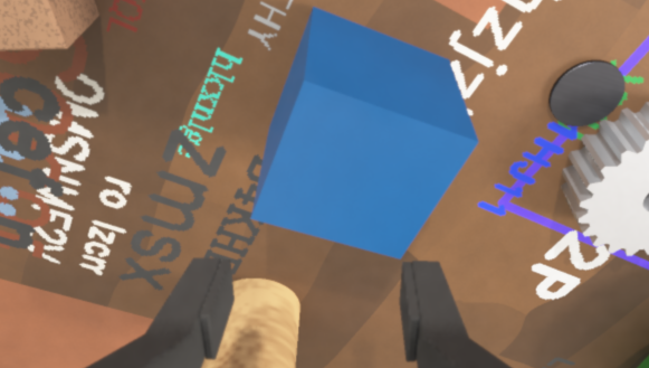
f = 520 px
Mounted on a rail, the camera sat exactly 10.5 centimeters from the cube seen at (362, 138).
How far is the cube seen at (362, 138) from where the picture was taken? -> 10.5 centimeters
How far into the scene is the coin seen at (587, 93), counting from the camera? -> approximately 13.7 centimeters
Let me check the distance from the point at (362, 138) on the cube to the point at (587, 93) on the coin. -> approximately 7.4 centimeters
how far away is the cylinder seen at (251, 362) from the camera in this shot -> approximately 16.5 centimeters
